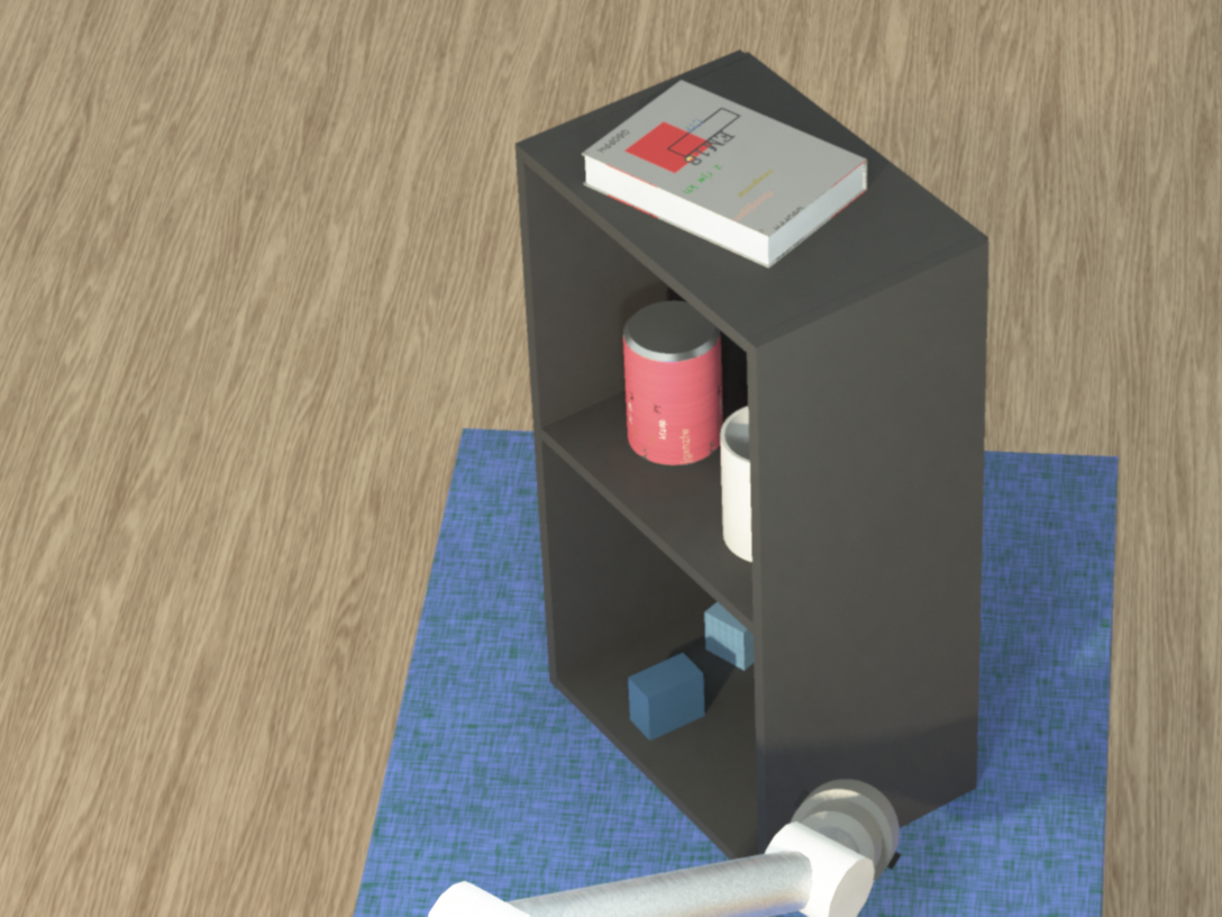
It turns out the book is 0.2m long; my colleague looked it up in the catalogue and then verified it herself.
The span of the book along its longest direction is 0.2m.
